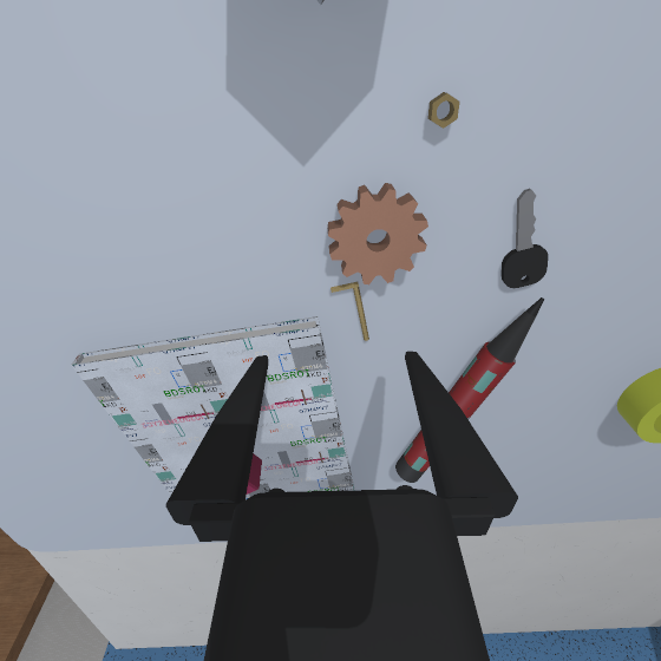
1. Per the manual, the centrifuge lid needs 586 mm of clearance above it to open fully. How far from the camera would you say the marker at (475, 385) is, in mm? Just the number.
206
